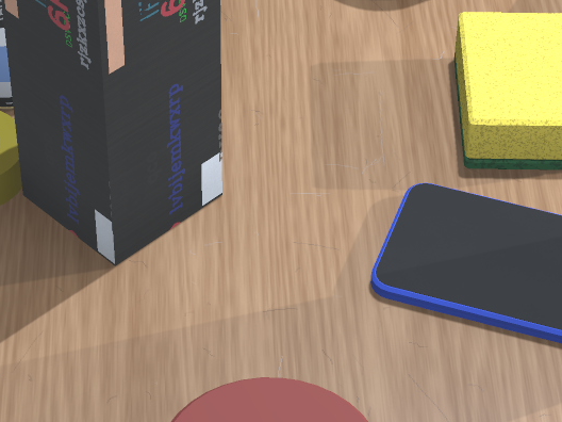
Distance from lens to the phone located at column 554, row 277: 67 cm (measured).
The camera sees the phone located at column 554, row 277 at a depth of 67 cm.
